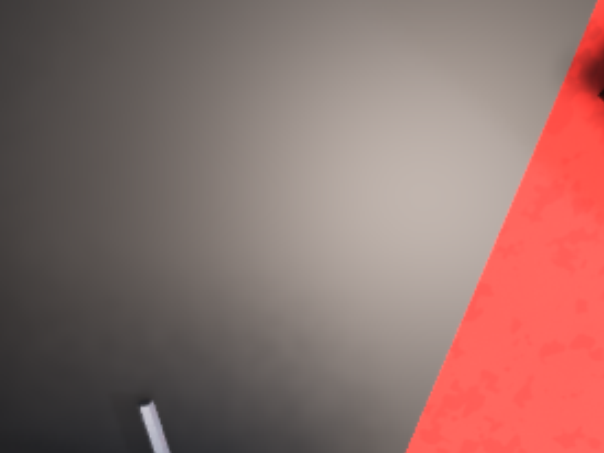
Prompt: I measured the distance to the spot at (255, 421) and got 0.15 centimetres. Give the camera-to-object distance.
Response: About 16.9 centimetres, going by the photo. Is 0.15 centimetres a typo?

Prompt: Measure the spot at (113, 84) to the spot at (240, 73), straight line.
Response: Roughly 2.7 centimetres

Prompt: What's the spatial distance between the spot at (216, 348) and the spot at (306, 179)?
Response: Roughly 4.5 centimetres

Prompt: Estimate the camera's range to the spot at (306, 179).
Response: Roughly 15.8 centimetres

